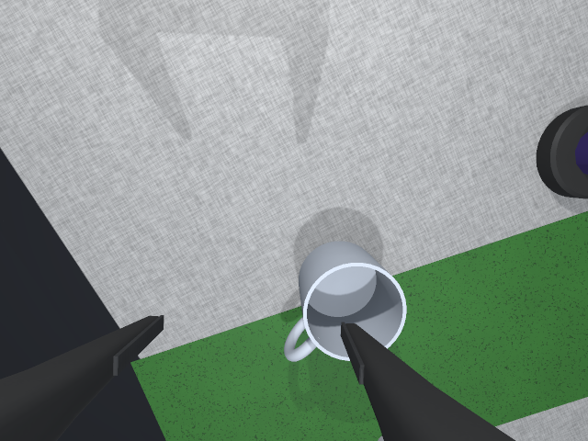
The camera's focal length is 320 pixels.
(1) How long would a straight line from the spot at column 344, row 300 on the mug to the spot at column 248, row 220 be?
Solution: About 13 centimetres
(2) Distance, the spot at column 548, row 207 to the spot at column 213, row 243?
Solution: About 34.5 centimetres
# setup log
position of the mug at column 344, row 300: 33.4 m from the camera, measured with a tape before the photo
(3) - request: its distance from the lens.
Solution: That 33.4 m doesn't fit this picture. I'd estimate 33.4 centimetres.
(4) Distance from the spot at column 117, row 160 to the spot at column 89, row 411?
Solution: About 136.8 centimetres
